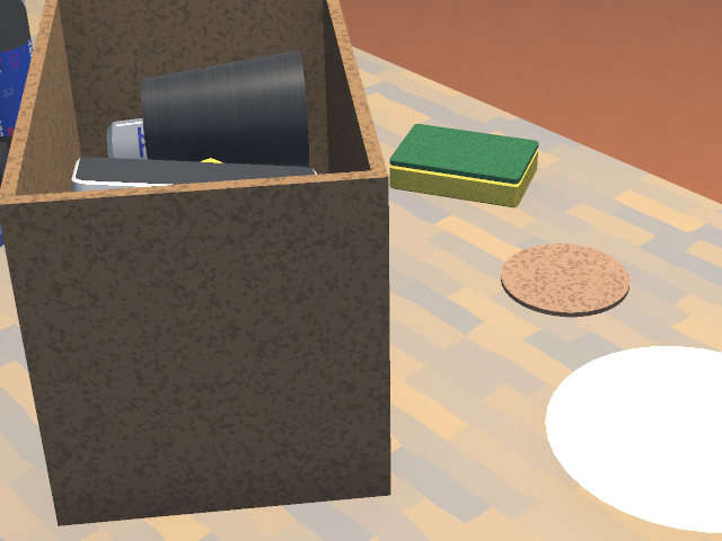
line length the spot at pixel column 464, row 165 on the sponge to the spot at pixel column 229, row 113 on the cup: 32.5 cm.
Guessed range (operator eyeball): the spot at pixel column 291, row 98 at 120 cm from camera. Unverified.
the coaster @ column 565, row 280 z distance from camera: 99.3 cm.
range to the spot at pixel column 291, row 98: 81.9 cm.
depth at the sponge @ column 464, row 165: 109.9 cm.
